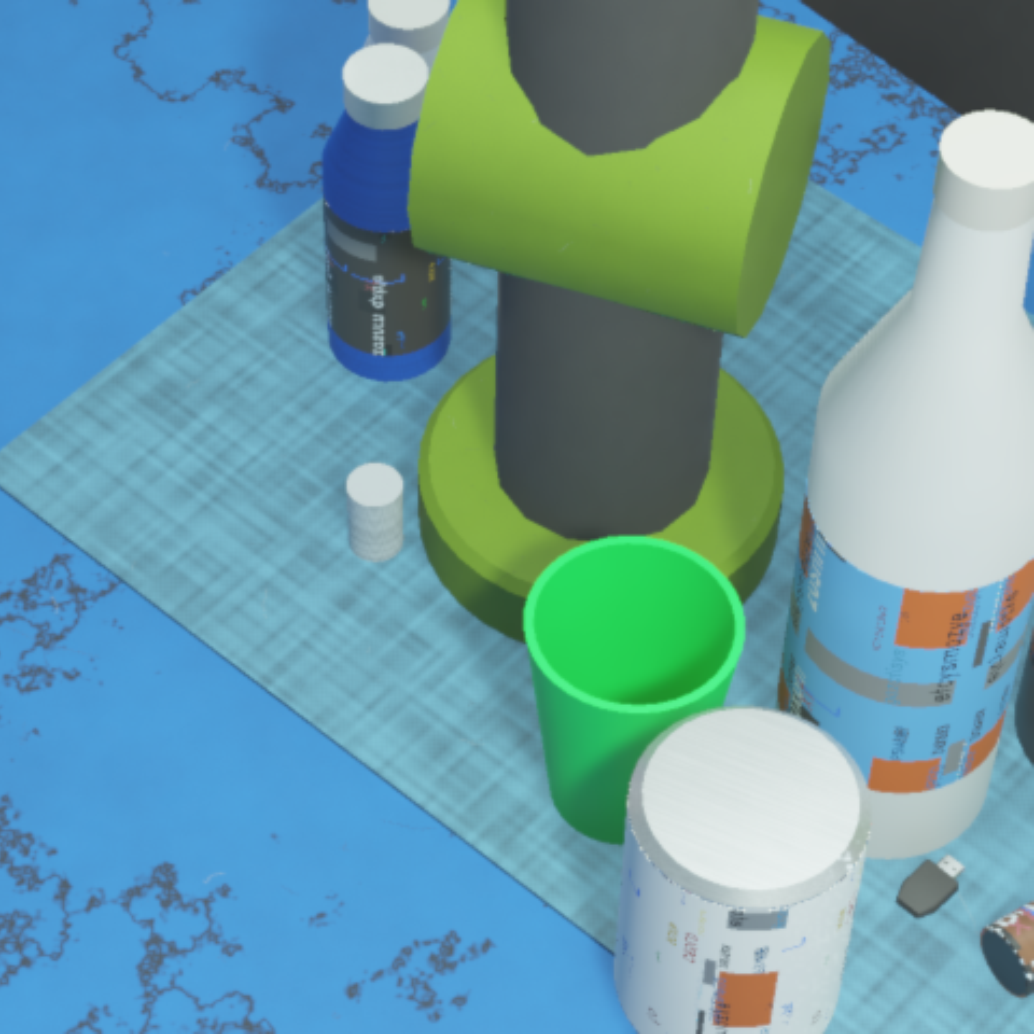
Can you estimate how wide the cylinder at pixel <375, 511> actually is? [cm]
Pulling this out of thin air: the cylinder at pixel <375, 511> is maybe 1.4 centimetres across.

1.9 centimetres

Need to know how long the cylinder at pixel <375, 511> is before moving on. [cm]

3.7 centimetres

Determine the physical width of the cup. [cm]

6.3 centimetres

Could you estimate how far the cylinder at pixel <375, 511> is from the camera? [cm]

117.1 centimetres

